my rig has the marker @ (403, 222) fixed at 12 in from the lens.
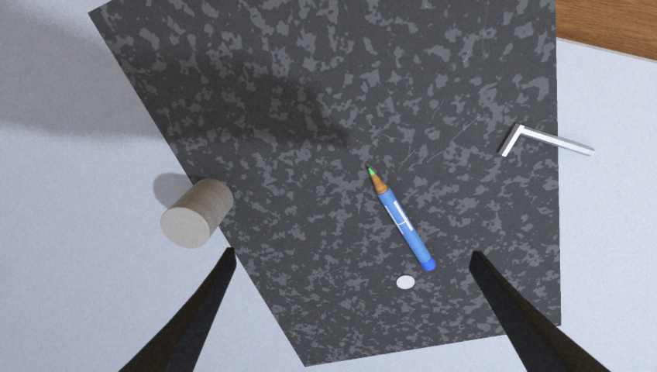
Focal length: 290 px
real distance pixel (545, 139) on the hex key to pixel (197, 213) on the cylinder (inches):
12.8
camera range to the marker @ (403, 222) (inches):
12
